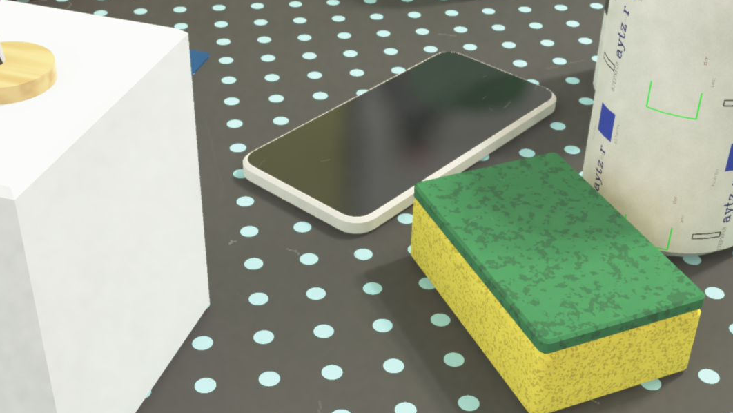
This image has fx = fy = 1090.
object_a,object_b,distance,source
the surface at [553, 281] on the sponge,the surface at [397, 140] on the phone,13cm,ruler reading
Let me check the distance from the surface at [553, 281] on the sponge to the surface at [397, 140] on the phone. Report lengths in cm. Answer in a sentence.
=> A string stretched from the surface at [553, 281] on the sponge to the surface at [397, 140] on the phone would measure 13 cm.
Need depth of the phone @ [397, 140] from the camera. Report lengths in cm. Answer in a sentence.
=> The camera sees the phone @ [397, 140] at a depth of 44.3 cm.
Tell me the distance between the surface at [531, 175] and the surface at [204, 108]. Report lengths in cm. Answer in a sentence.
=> The 3D distance between the surface at [531, 175] and the surface at [204, 108] comes to 16.3 cm.
